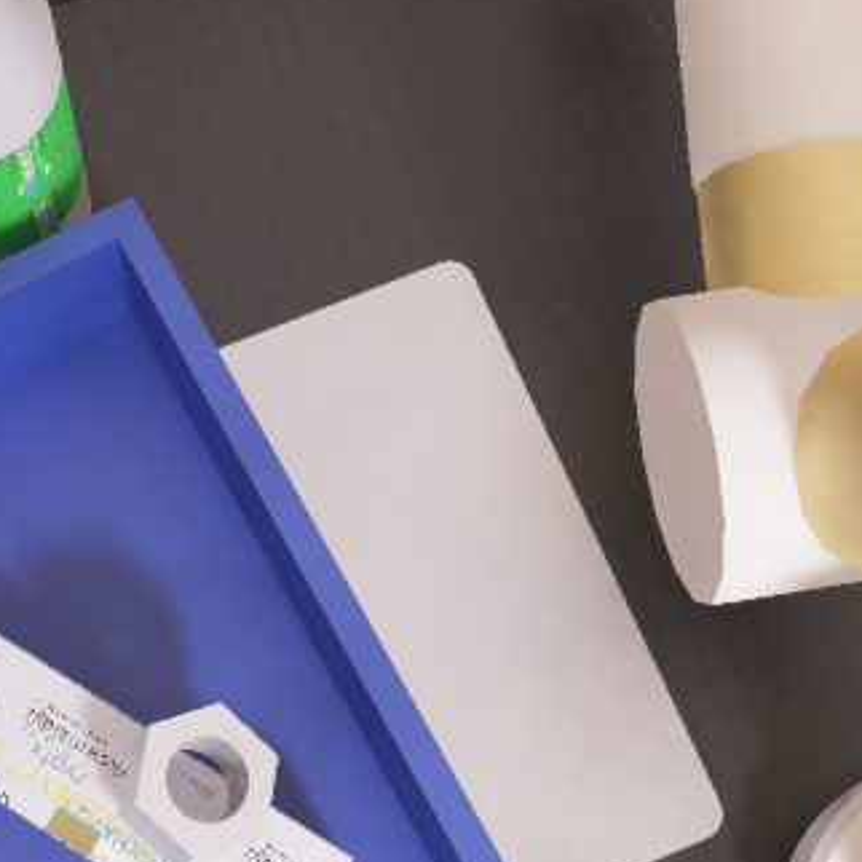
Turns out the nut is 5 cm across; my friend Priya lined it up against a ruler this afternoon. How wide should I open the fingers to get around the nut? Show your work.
Physical span = 5.0 cm (given)
So the width is 5.0 cm.
